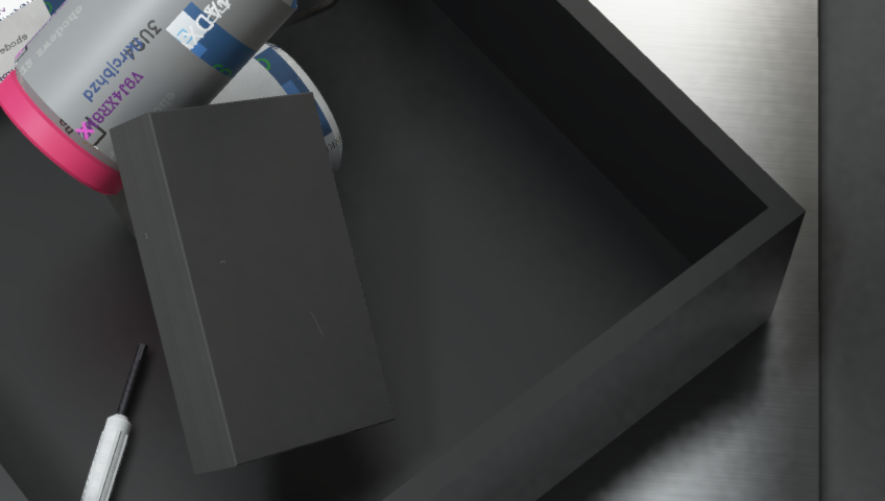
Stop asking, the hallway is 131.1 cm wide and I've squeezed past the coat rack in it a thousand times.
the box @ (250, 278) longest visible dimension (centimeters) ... 17.3
